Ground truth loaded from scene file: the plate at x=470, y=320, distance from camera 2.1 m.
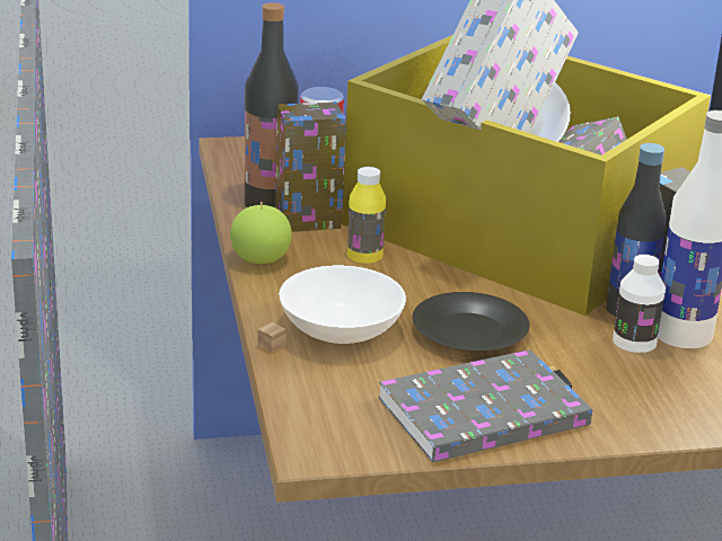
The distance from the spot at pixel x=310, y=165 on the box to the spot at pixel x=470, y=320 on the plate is 0.37 m.
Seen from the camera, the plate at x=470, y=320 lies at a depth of 2.1 m.
